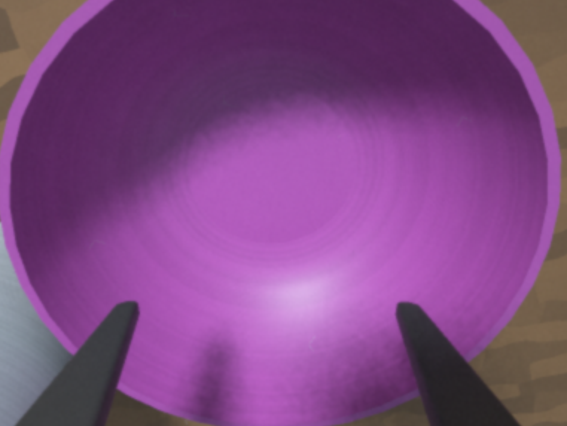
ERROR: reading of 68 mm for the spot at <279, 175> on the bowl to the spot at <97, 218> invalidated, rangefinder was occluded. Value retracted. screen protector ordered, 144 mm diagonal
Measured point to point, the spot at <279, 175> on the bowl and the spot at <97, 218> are 64 mm apart.
